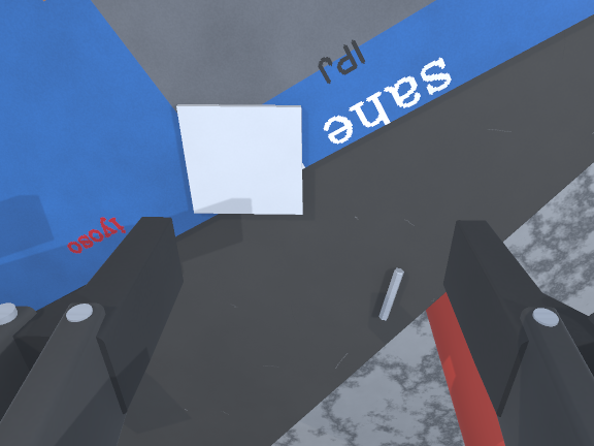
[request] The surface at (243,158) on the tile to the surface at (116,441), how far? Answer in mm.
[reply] ~118 millimetres
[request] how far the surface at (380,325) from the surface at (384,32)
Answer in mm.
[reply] ~155 millimetres
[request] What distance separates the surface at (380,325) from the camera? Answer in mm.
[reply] ~239 millimetres
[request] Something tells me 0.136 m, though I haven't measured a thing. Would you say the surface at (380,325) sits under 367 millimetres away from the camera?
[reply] yes
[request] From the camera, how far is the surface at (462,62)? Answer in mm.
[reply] ~158 millimetres
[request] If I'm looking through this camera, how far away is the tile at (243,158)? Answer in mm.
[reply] ~183 millimetres
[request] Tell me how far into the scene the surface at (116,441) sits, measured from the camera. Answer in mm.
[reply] ~92 millimetres
